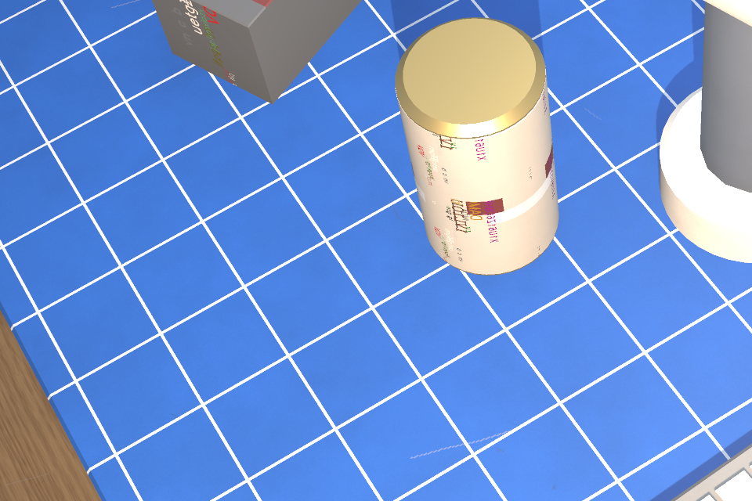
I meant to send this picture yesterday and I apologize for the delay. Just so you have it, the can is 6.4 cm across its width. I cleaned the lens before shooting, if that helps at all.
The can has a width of 6.4 cm.
